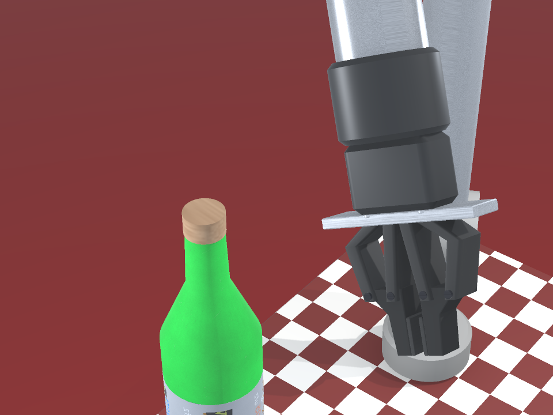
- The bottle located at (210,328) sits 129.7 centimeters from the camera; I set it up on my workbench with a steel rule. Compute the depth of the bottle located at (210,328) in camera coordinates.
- 129.7 centimeters
